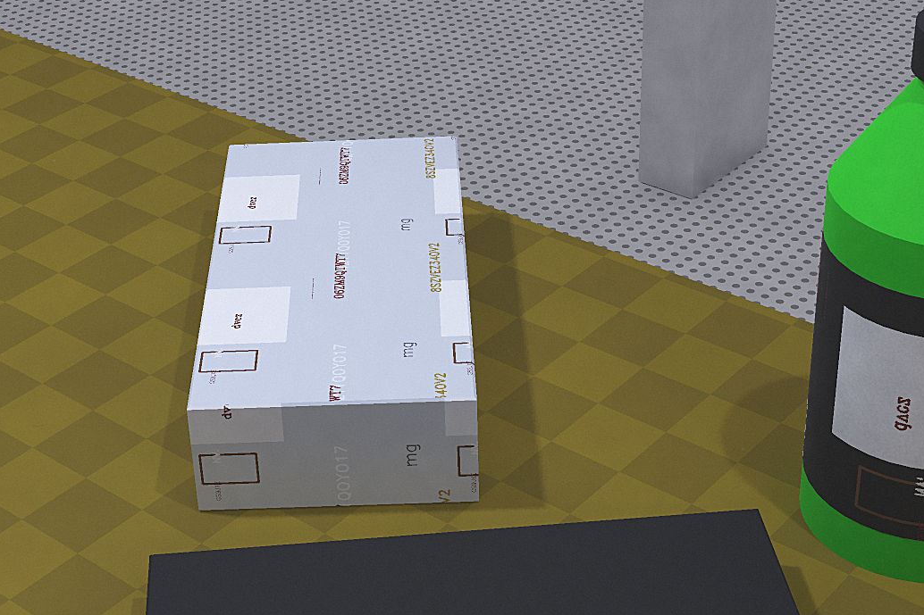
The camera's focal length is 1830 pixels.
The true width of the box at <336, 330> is 85 millimeters.
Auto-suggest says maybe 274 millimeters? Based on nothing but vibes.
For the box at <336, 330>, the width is 85 millimeters.
